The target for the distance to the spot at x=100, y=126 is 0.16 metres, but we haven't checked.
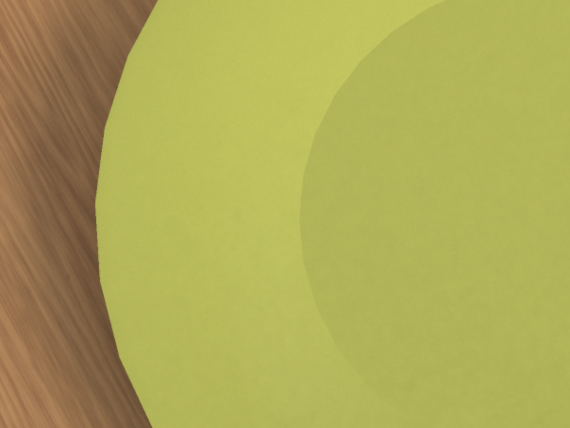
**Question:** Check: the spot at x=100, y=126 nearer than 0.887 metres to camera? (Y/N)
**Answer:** Y

